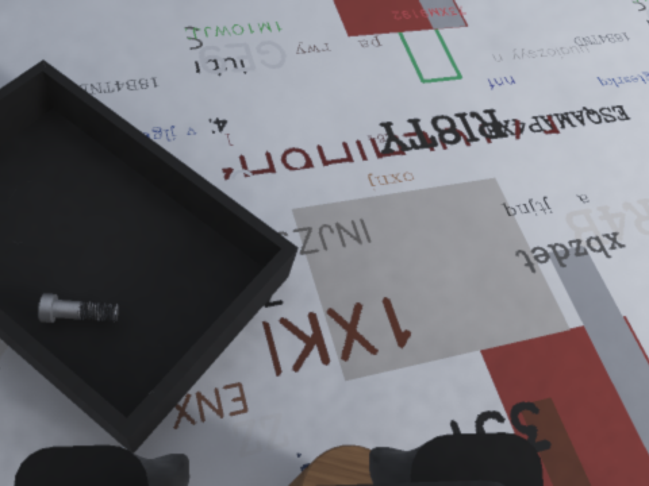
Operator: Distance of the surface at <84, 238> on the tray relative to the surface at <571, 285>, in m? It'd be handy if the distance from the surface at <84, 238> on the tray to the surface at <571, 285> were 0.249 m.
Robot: 0.247 m
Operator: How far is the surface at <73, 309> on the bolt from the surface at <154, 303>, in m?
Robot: 0.036 m
